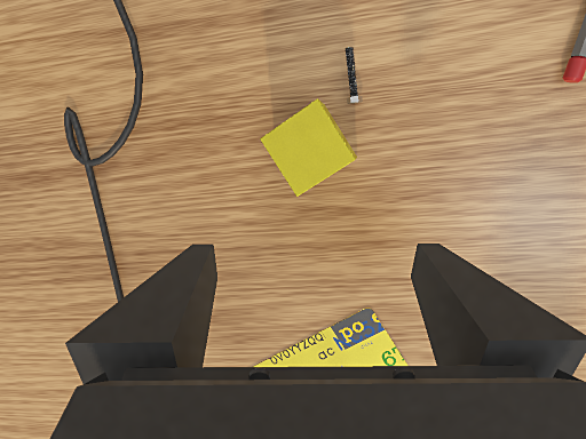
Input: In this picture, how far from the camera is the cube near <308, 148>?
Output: 16.6 centimetres, roughly.
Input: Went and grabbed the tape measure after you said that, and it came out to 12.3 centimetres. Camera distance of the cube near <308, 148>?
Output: It's 12.3 centimetres away.
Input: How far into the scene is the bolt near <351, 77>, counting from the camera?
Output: It's 13.4 centimetres away.
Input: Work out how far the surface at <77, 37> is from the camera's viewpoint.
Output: Depth: 15.2 centimetres.
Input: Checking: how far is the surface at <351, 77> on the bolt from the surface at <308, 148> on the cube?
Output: 3.2 centimetres
